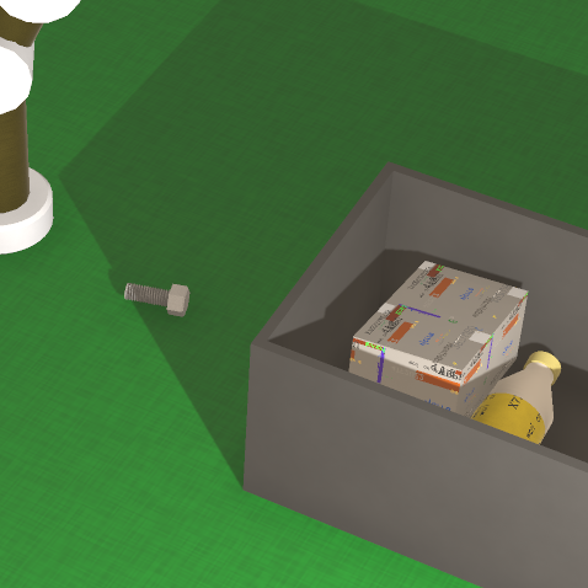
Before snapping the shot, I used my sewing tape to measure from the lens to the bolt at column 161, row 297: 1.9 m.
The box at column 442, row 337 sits 1.72 m from the camera.
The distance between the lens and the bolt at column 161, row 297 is 1.9 m.
